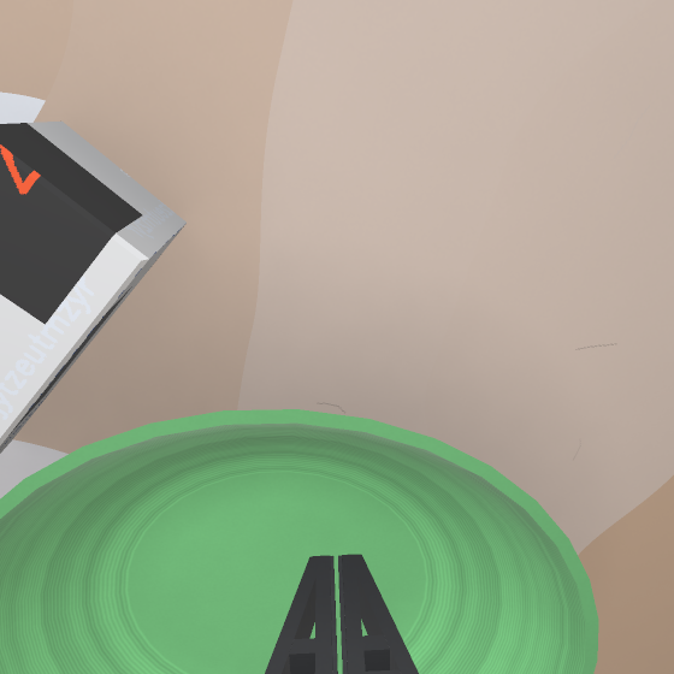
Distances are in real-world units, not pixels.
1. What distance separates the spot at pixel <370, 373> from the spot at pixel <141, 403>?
2.3 inches
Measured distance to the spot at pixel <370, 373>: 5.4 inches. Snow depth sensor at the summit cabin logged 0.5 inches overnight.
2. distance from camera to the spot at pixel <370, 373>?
5.4 inches
